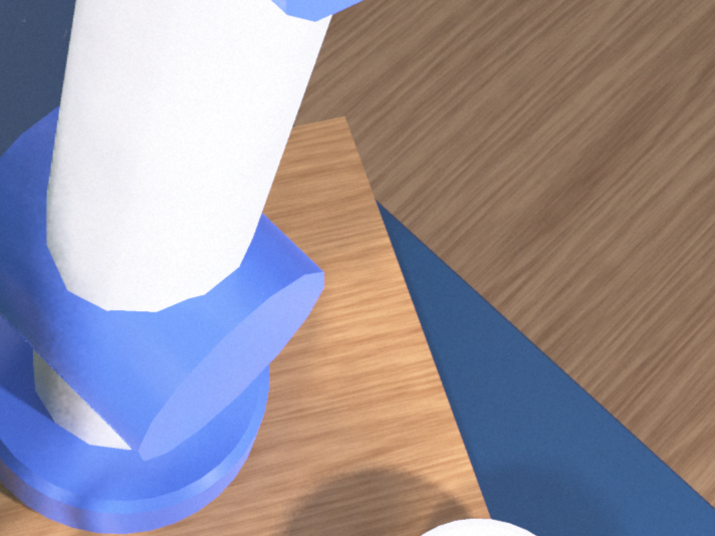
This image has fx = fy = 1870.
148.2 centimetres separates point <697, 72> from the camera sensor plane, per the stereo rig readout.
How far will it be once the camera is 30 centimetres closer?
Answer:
118.2 centimetres
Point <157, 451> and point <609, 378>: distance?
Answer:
82.6 centimetres
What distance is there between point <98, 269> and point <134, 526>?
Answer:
14.6 centimetres
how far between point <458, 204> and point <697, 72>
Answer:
23.8 centimetres
